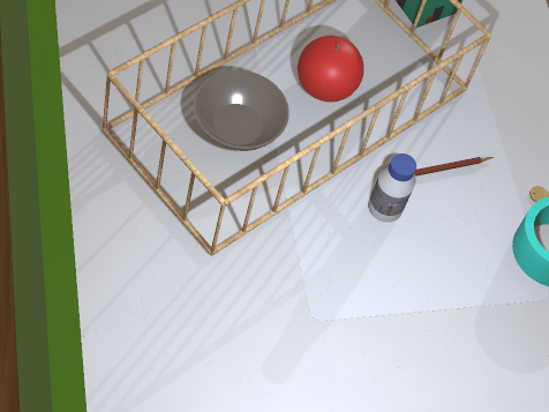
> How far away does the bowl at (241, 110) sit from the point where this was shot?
The distance between the lens and the bowl at (241, 110) is 1627 mm.
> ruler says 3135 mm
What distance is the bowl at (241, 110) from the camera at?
Seen from the camera, the bowl at (241, 110) lies at a depth of 3135 mm.
